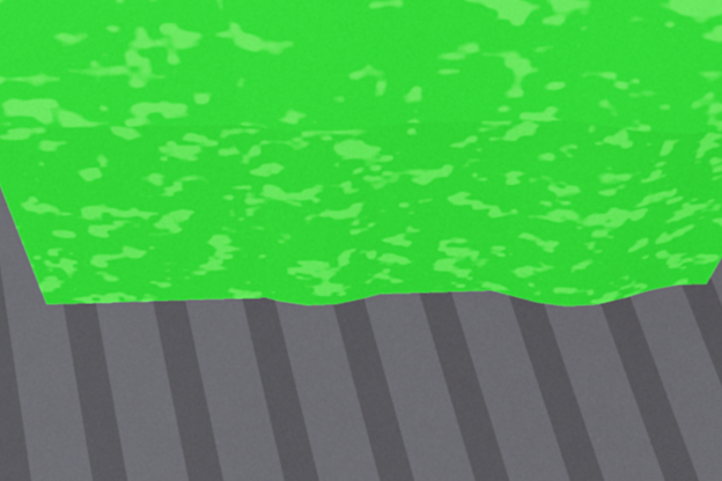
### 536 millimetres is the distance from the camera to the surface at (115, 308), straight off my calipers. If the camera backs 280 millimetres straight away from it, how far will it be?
That comes to 816 millimetres.

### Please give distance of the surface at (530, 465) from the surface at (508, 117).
The vector from the surface at (530, 465) to the surface at (508, 117) has a length of 286 millimetres.

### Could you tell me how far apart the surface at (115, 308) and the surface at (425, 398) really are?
A string stretched from the surface at (115, 308) to the surface at (425, 398) would measure 119 millimetres.

